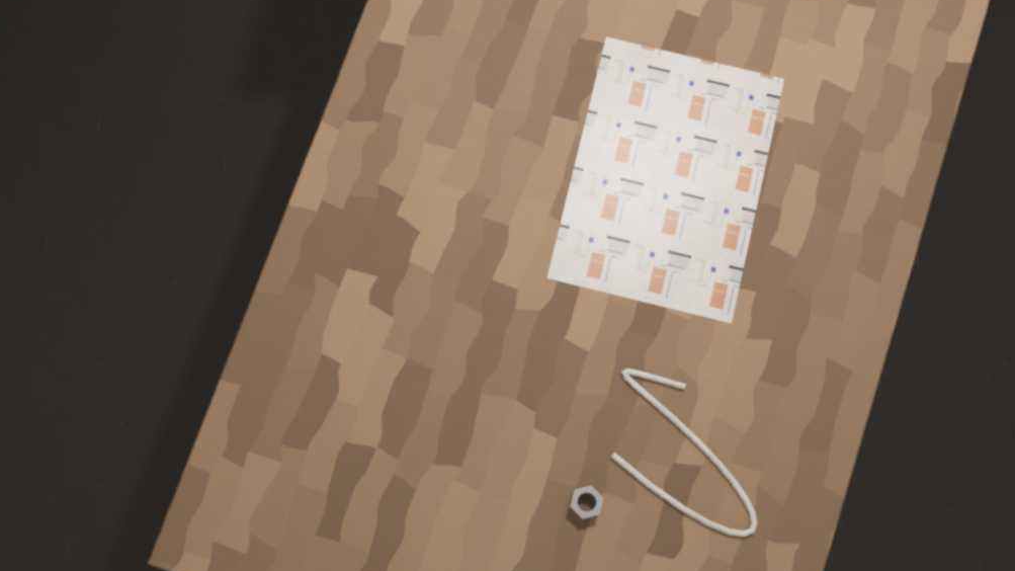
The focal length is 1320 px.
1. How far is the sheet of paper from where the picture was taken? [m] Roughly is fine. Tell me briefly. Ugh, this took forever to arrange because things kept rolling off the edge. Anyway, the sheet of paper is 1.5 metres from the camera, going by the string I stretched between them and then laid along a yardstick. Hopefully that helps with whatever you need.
The depth is 1.5 metres.
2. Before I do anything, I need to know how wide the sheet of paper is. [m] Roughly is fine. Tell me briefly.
0.2 metres
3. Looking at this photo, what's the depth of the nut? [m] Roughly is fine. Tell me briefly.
The depth is 1.4 metres.
